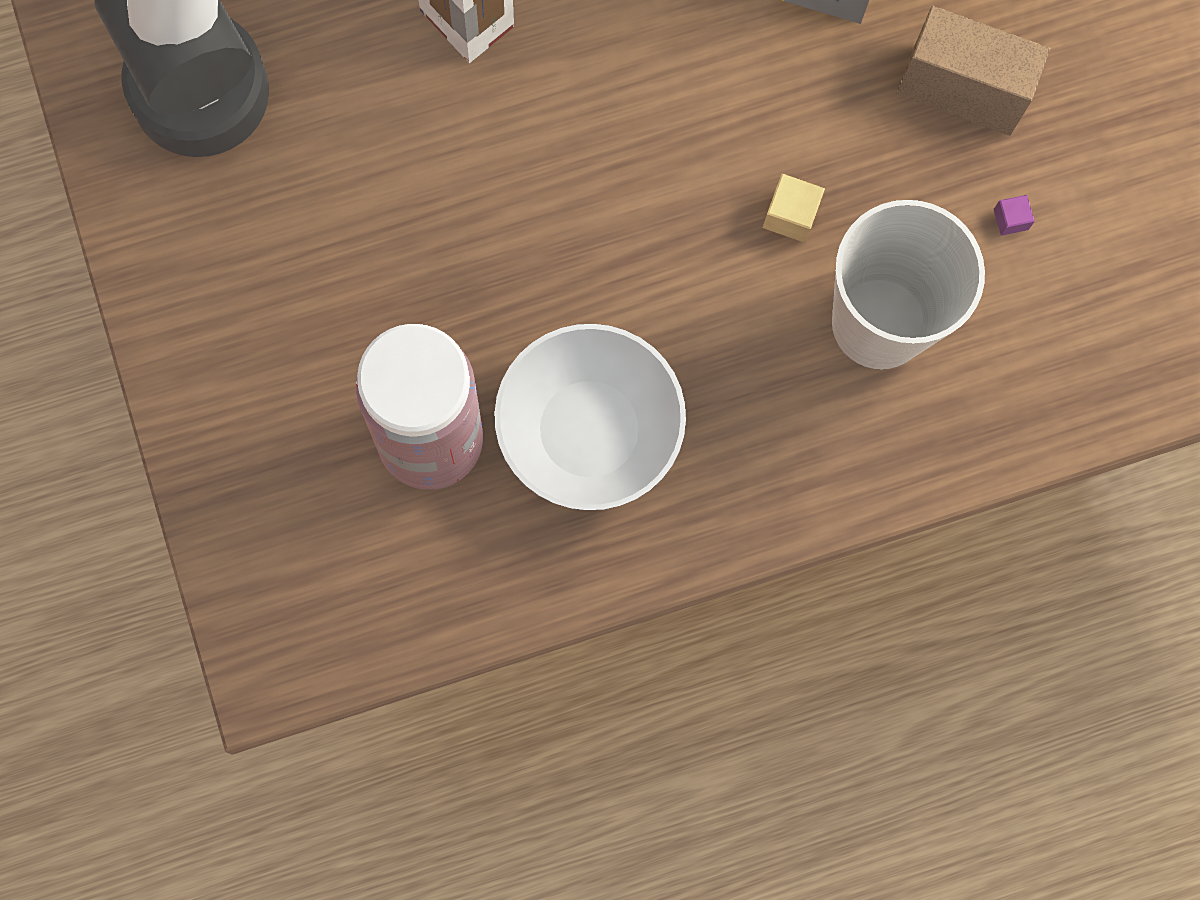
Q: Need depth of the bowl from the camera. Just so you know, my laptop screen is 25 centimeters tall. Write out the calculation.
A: Real size ≈ 10.8 cm
Edges: (495, 417), (685, 417)
Size in pixels = 685 - 495 = 190 px
Focal length ≈ 1970 px
Depth = focal length × real size / size in pixels = 1970 × 10.8 / 190 = 112.0 cm
